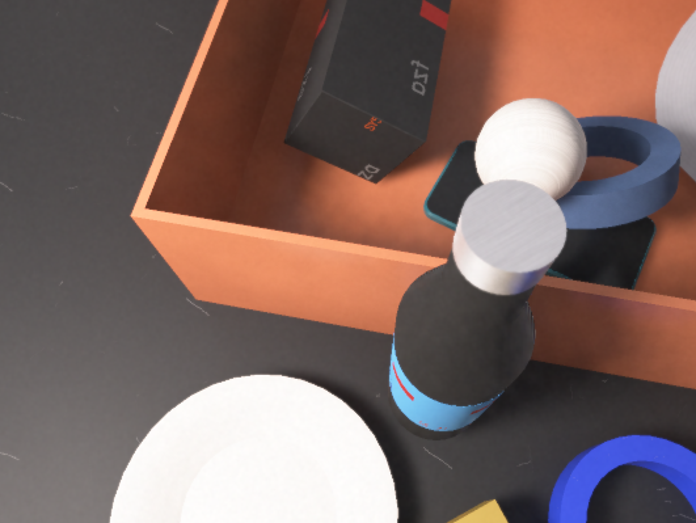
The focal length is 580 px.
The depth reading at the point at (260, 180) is 44.1 cm.
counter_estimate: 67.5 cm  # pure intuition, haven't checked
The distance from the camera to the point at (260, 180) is 44.1 cm.
